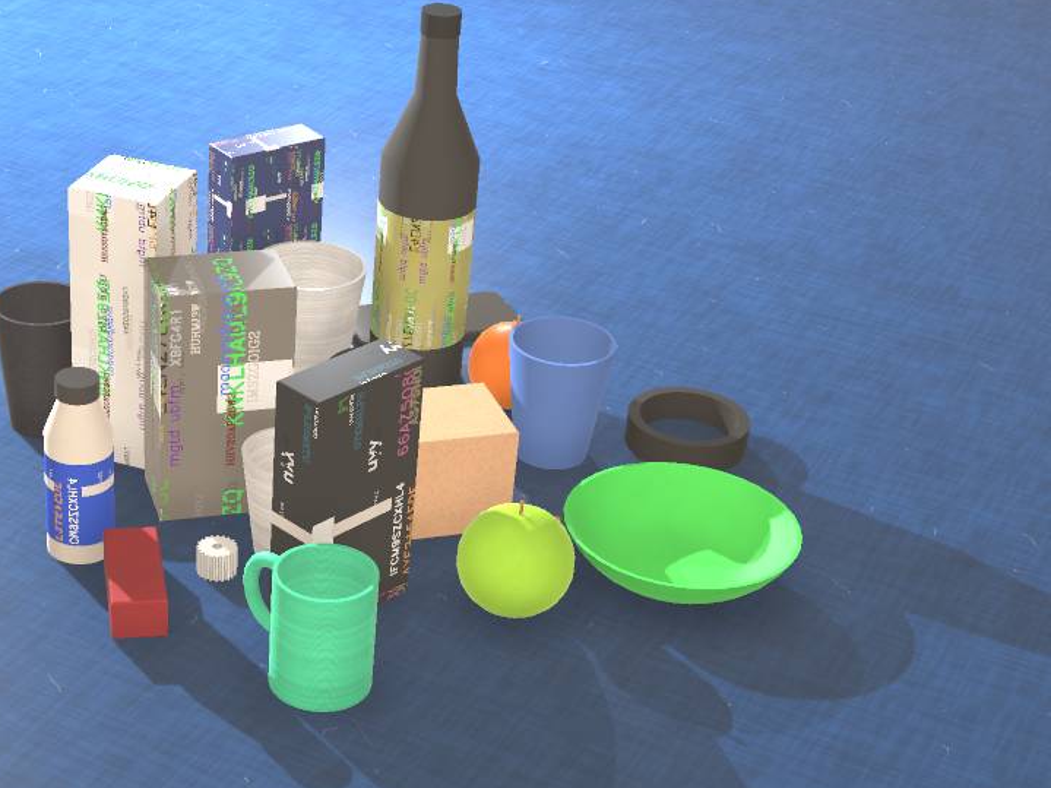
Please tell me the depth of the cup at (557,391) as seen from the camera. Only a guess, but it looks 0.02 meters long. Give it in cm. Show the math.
Physical size ≈ 11.5 cm
Edges: (562, 317), (562, 468)
Size in pixels = 468 − 317 = 151 px
Focal length ≈ 2100 px
Distance from the camera = focal length × physical size / size in pixels = 2100 × 11.5 / 151 = 159.9 cm
